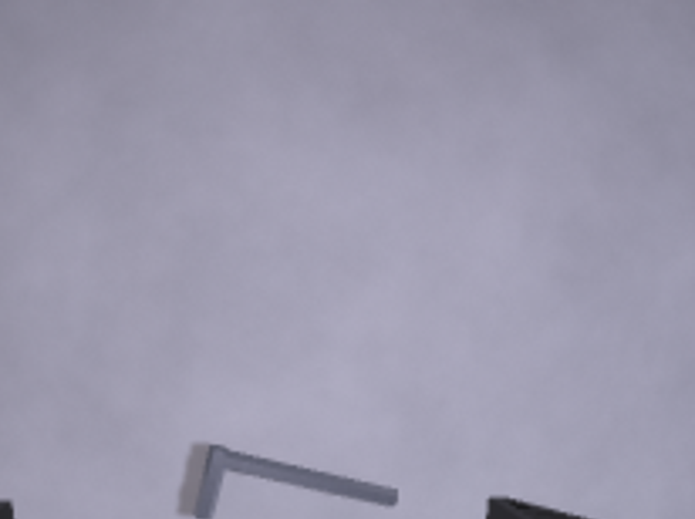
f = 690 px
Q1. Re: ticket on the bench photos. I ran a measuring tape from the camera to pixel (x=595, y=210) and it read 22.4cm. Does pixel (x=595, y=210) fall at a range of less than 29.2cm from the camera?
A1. yes

